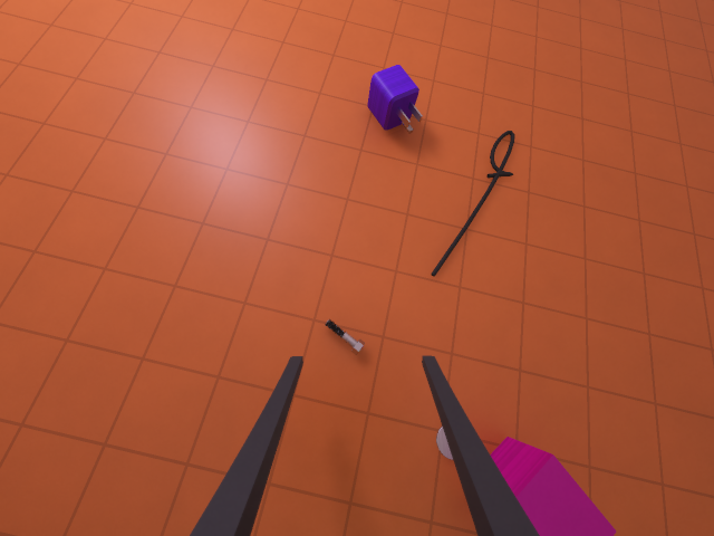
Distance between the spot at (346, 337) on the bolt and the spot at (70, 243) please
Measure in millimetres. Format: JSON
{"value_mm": 214}
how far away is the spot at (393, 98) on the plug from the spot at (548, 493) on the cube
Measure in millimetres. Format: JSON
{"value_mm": 280}
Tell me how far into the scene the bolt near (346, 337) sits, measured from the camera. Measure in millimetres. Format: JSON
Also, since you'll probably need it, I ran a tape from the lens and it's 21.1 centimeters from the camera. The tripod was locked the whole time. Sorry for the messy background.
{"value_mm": 211}
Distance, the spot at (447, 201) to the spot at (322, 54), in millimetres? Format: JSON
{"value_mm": 198}
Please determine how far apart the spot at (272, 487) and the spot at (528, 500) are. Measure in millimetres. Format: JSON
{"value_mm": 146}
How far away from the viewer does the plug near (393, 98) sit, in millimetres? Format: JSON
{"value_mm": 245}
